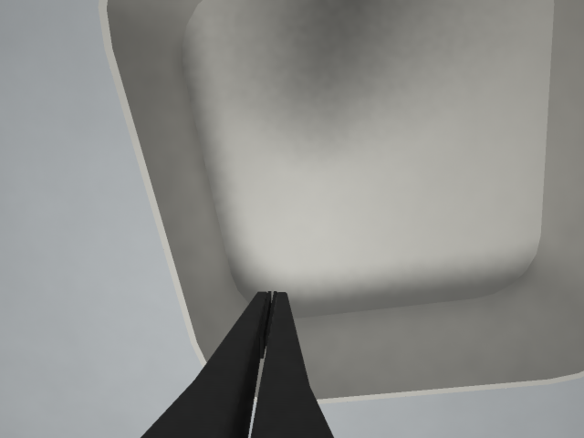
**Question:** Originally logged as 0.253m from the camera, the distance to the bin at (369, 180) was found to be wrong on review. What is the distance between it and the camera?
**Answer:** 0.228m.

